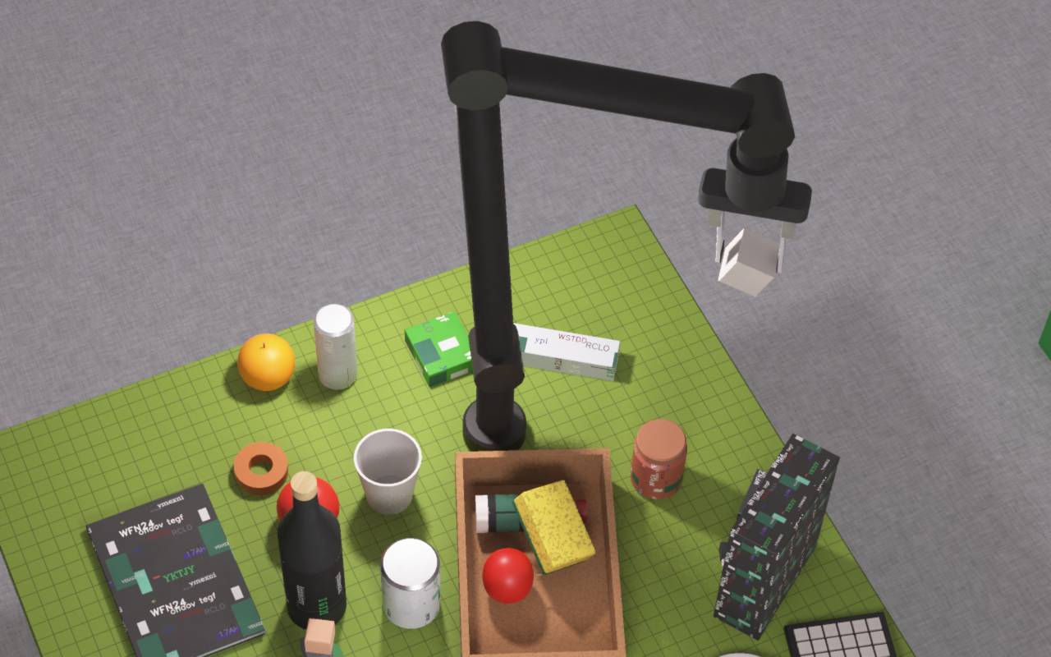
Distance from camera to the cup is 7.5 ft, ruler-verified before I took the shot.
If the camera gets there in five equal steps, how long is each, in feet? 1.5 ft
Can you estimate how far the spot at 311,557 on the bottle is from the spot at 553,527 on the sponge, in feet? 0.8 ft
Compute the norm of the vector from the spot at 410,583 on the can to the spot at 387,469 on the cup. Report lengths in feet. 0.6 ft
